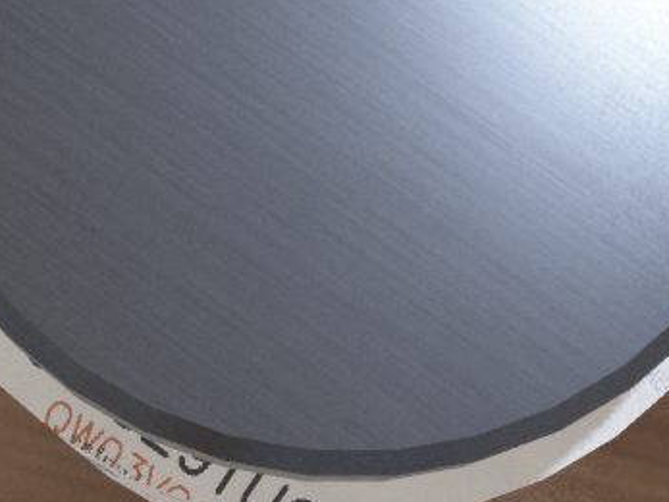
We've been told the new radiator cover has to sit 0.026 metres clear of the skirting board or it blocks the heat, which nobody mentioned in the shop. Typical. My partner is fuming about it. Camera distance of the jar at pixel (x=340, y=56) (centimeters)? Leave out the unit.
16.9
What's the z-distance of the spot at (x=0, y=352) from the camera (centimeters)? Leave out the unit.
18.1
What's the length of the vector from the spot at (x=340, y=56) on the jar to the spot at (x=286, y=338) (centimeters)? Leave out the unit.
2.4
